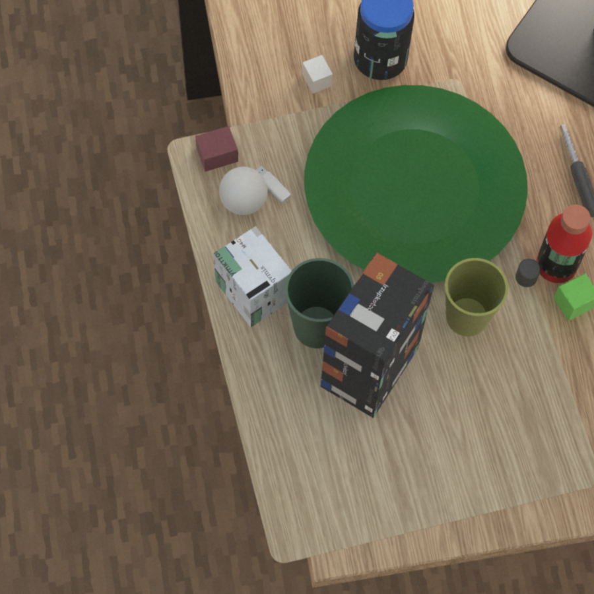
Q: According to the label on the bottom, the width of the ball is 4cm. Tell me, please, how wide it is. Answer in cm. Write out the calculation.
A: Real span ≈ 4.0 cm (your figure)
There's nothing to calculate: the width is 4.0 cm.
